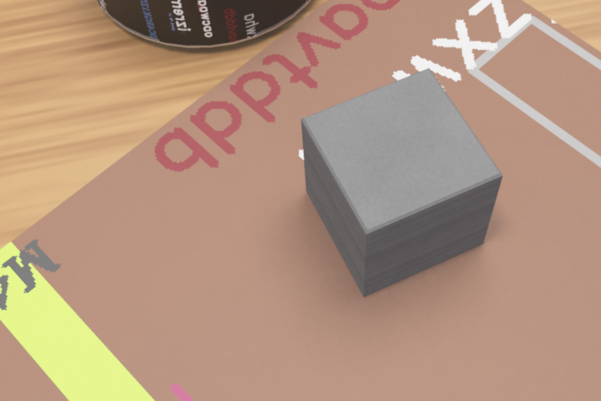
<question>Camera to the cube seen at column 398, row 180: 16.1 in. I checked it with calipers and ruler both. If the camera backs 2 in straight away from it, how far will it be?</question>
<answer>18.1 in</answer>
